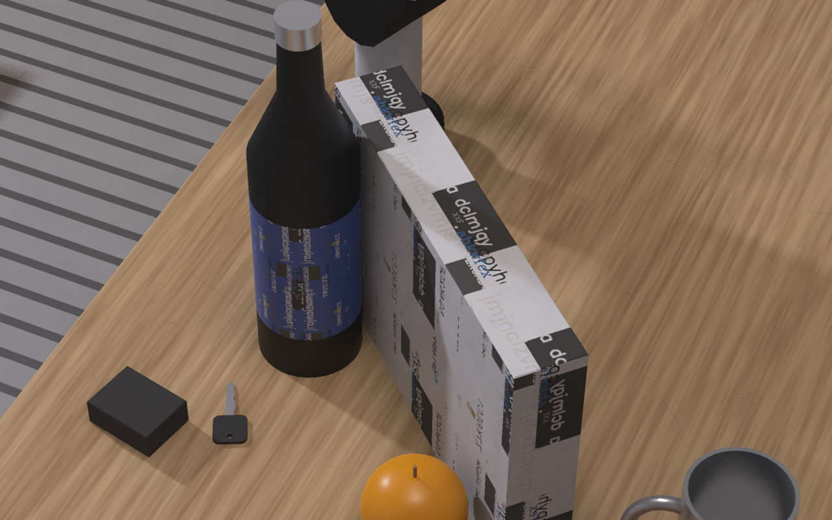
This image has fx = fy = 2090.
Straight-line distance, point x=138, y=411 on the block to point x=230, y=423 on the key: 0.07m.
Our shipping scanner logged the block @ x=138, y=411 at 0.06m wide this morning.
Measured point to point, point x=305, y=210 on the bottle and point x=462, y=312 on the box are 0.15m apart.
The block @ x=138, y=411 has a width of 0.06m.
